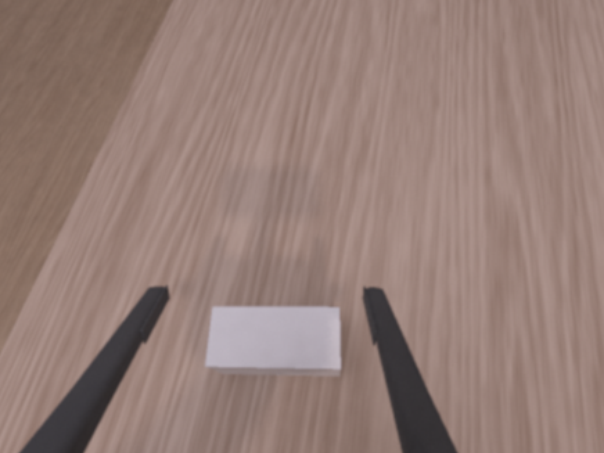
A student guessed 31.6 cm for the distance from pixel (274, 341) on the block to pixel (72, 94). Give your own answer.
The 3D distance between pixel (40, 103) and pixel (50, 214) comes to 61.1 cm.
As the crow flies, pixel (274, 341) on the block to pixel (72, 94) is 193.7 cm.
